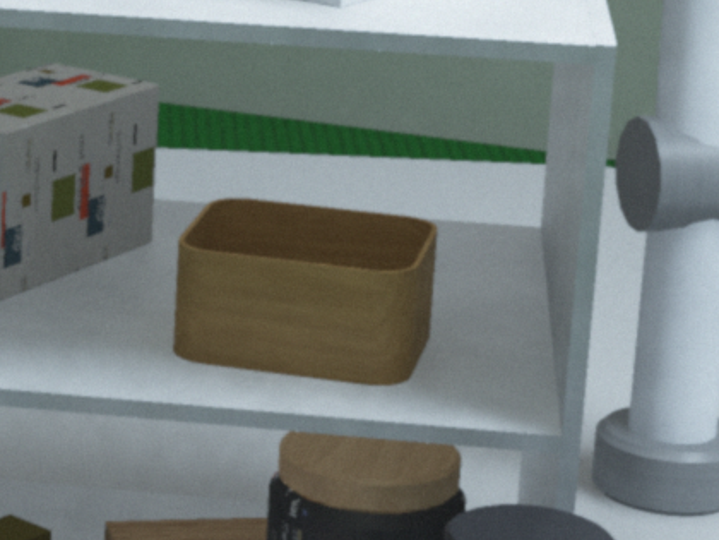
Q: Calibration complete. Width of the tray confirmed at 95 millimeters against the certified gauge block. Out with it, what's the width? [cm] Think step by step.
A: Real span = 9.5 cm (as stated)
Answer: 9.5 cm
